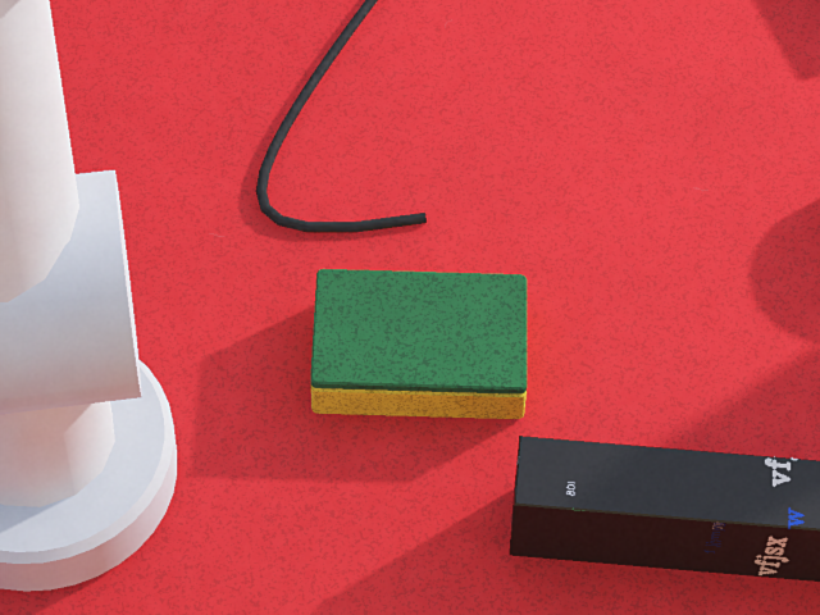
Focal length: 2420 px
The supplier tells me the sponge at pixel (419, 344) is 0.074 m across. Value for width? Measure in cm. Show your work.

True size = 7.4 cm, as given
Answer: 7.4 cm
